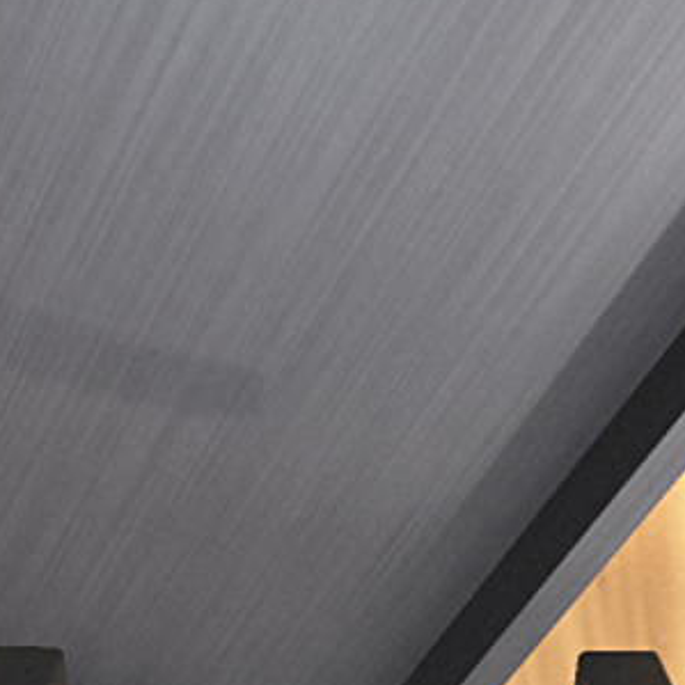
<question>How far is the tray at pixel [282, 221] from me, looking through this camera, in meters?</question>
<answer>0.15 m</answer>
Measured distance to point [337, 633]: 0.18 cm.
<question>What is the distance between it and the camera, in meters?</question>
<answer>About 0.183 m, going by the photo. Is 0.18 cm a typo?</answer>
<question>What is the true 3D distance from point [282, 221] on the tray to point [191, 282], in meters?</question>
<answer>0.017 m</answer>
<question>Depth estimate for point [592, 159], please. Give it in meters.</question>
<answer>0.148 m</answer>
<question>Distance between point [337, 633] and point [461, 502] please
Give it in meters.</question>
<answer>0.034 m</answer>
